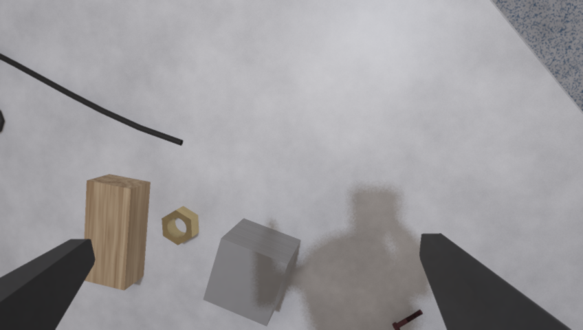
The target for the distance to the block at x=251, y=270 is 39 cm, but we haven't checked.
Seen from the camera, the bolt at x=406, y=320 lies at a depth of 39 cm.
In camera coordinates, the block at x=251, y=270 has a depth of 35.3 cm.
